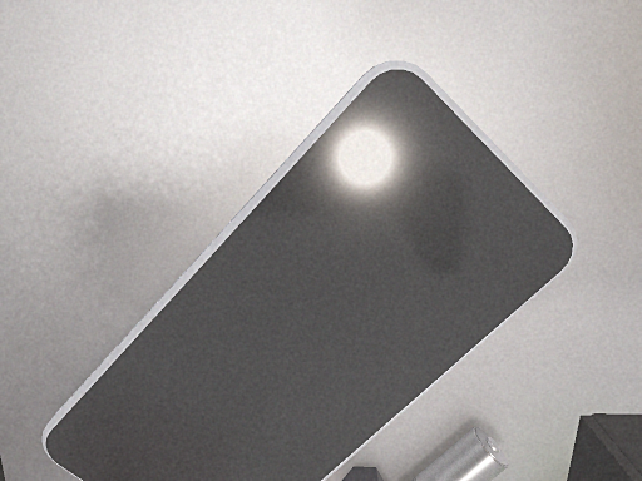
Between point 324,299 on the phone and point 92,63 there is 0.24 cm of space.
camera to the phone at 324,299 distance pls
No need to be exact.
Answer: Estimated at 14 cm.
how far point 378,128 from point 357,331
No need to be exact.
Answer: About 6 cm, straight-line.
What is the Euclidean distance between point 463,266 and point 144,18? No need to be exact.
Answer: approx 10 cm
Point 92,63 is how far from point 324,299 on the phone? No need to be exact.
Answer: I think there's been a mix-up: it looks like 8 cm, not 0.24 cm.
